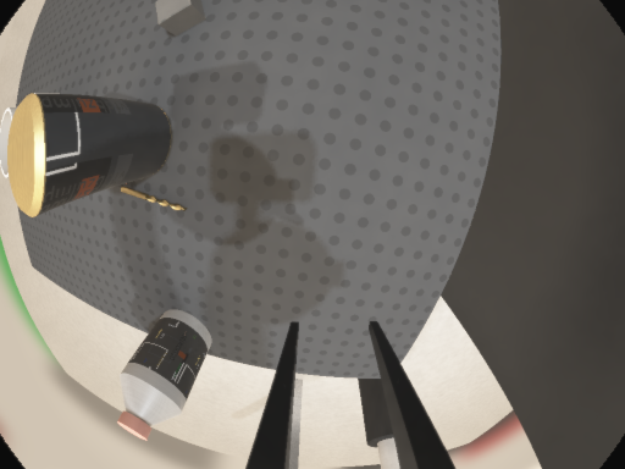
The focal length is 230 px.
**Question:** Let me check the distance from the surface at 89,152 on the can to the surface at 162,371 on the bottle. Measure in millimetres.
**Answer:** 179 mm

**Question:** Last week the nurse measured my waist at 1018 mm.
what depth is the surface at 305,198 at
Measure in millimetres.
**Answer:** 173 mm

